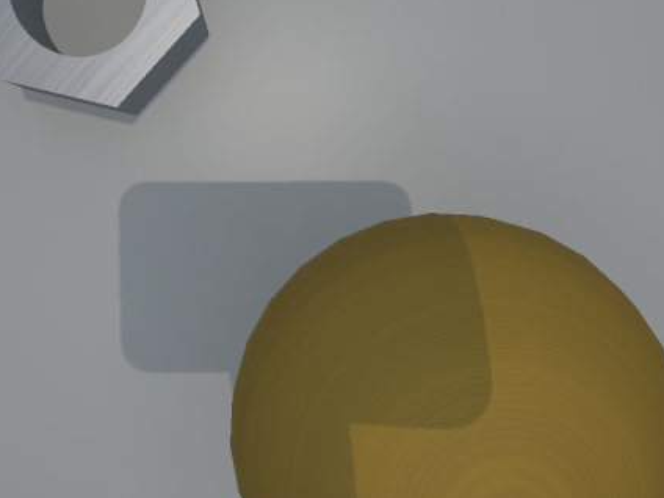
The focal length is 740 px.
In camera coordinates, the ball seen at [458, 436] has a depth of 9 centimeters.
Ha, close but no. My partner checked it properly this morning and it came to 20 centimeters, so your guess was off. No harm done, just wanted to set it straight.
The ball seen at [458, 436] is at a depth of 20 centimeters.
